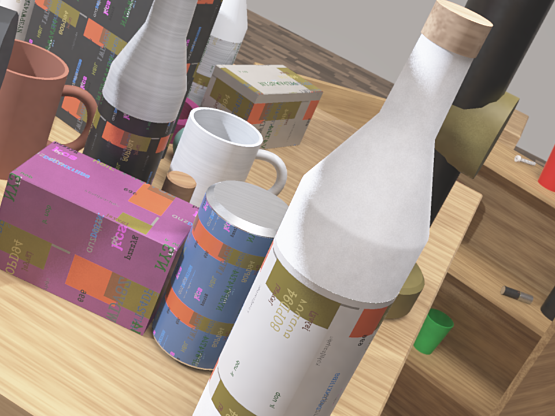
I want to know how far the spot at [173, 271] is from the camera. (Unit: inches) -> 23.1 in
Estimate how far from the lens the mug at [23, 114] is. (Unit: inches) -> 26.6 in
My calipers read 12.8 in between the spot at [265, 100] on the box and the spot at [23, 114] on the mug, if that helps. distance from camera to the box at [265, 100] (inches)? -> 37.5 in
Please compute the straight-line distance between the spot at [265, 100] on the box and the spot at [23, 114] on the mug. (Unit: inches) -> 12.8 in
